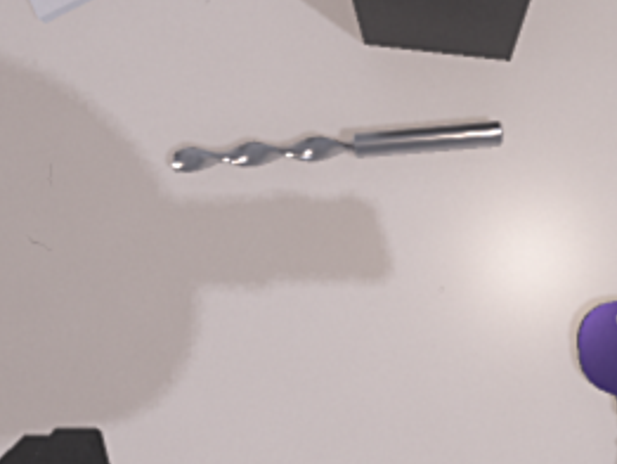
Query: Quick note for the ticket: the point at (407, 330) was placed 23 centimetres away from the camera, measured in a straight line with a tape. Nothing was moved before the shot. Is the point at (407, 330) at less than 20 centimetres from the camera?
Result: nope
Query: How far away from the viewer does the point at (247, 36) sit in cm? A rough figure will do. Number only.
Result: 25
